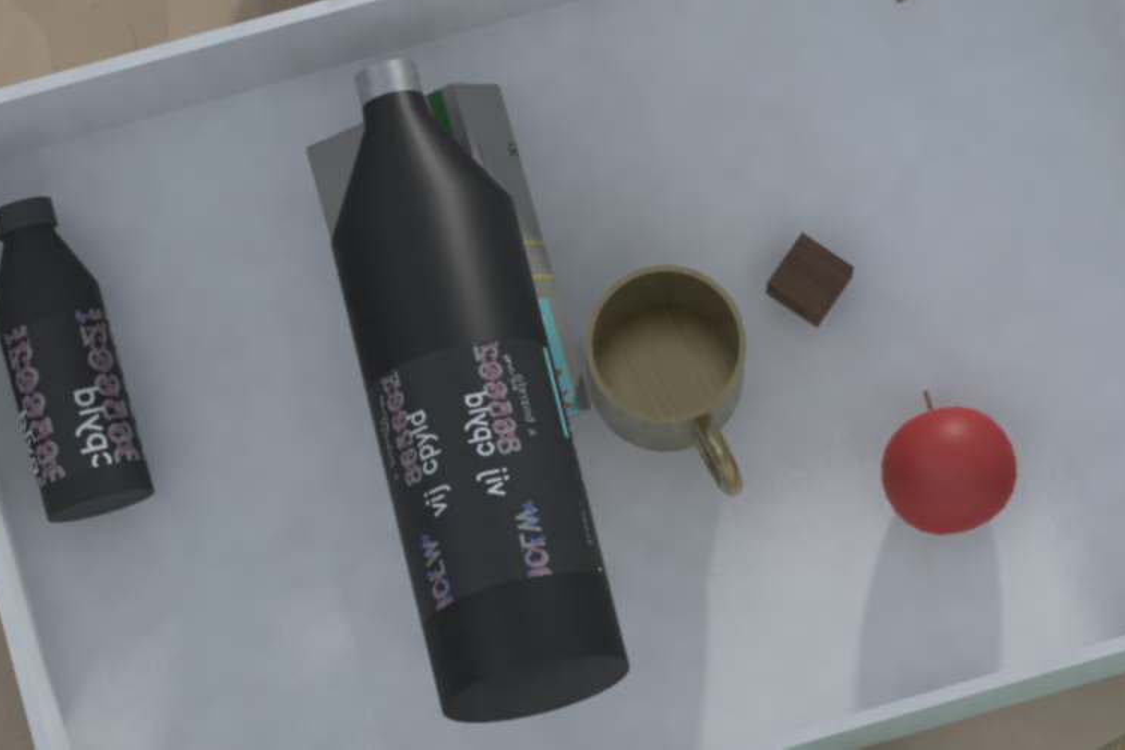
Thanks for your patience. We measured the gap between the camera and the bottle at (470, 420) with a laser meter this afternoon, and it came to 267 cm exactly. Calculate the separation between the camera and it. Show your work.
Distance ≈ 267.0 cm, as given
So the depth is 267.0 cm.
